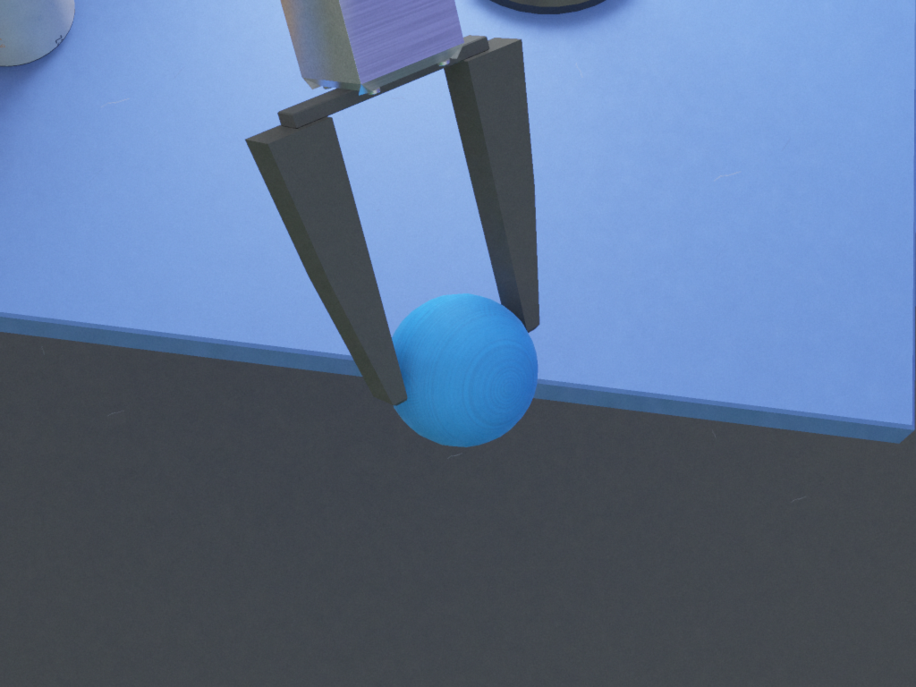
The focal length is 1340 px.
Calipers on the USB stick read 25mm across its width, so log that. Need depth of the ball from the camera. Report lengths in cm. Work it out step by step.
True size ≈ 5.8 cm
Endpoints: (401, 371), (537, 369)
Size in the image = √((537 − 401)² + (371 − 369)²) = 136 px
Distance = focal length × true size / size in the image = 1340 × 5.8 / 136 = 57.1 cm
